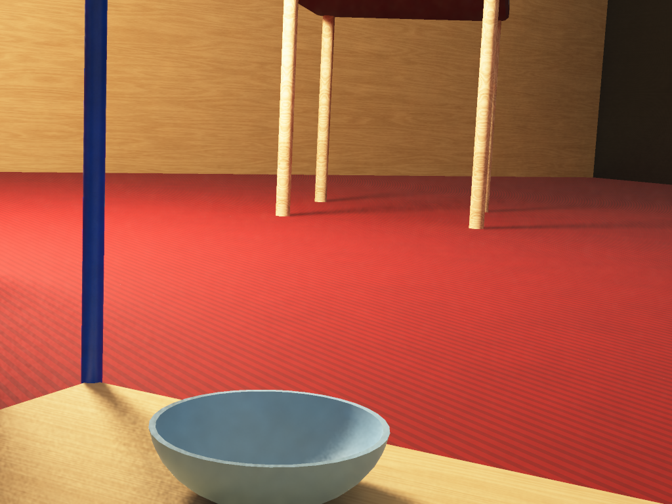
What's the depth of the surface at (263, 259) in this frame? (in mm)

about 1261mm

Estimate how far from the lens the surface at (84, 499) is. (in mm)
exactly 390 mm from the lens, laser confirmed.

390mm

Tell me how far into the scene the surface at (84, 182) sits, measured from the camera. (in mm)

about 543mm

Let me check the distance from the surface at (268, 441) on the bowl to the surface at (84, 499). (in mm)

about 90mm

